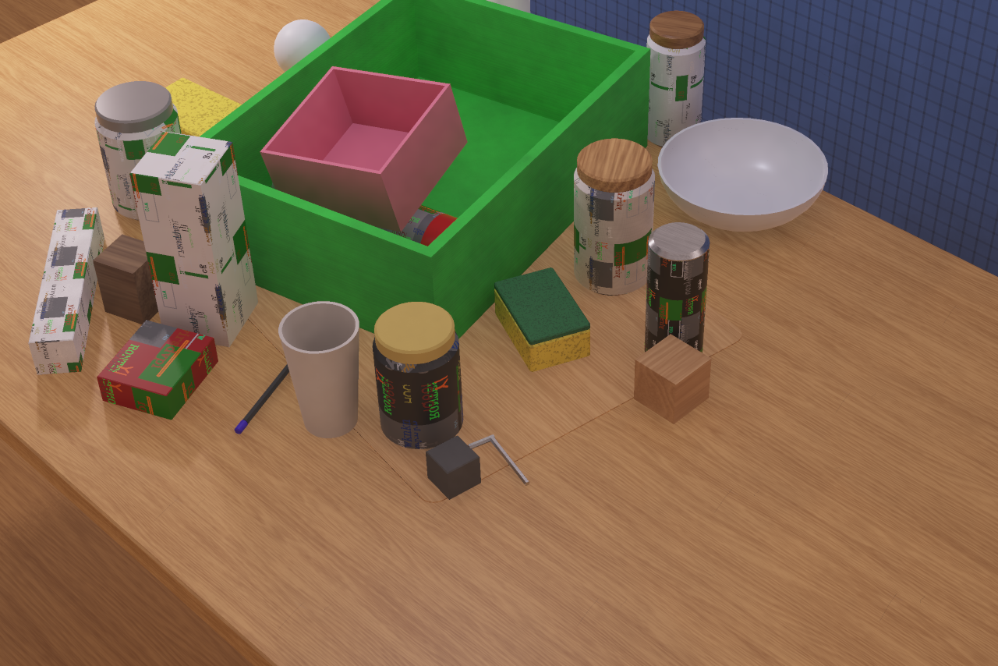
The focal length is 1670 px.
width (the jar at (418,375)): 7cm
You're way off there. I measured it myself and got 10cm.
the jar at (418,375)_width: 10cm
